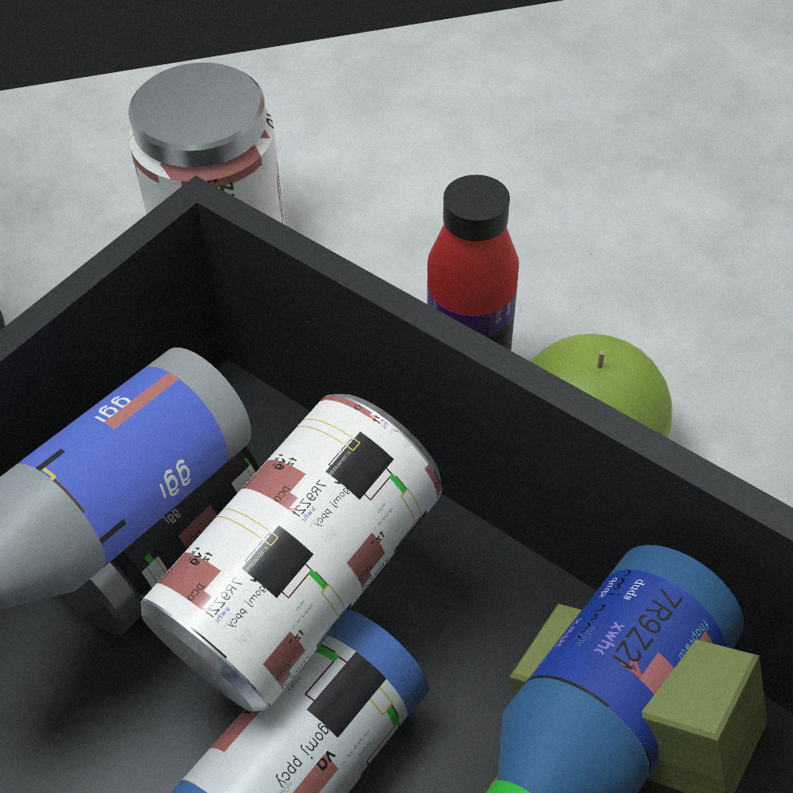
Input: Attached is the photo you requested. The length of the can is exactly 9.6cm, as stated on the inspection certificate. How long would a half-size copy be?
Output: That comes to 4.8cm.
